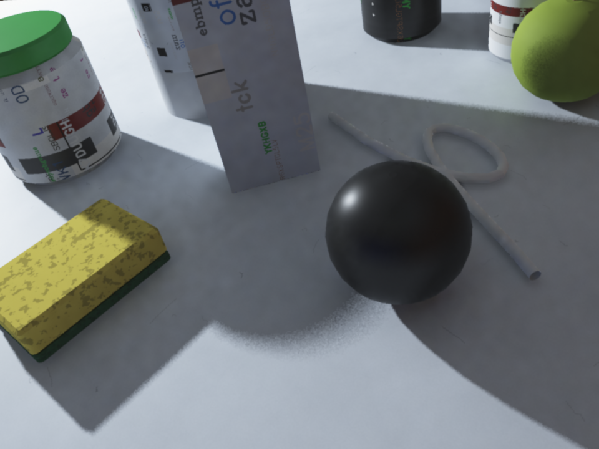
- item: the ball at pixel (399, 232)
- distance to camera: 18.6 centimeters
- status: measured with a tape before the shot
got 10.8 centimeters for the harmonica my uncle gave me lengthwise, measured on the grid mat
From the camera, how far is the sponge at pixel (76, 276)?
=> 23.6 centimeters
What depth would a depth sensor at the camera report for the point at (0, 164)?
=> 36 centimeters
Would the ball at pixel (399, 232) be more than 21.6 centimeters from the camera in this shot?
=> no
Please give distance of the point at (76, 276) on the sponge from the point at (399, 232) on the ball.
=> 13.6 centimeters
